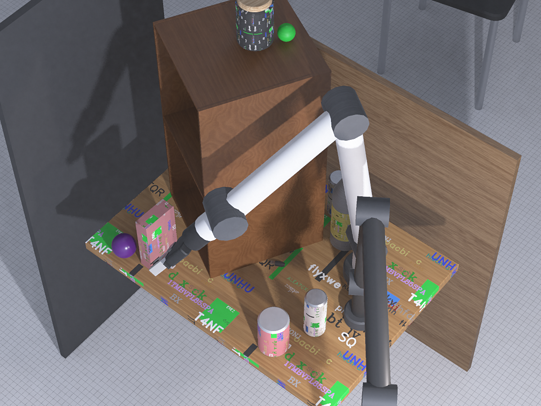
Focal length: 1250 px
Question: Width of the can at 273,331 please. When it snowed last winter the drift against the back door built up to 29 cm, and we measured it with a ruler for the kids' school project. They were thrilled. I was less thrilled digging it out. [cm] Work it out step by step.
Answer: Distance from the camera ≈ 287.1 cm
Edge pixels: (257, 331), (289, 331)
Size in pixels = 289 - 257 = 32 px
Physical size = distance from the camera · size in pixels / focal length = 287.1 · 32 / 1250 = 7.3 cm
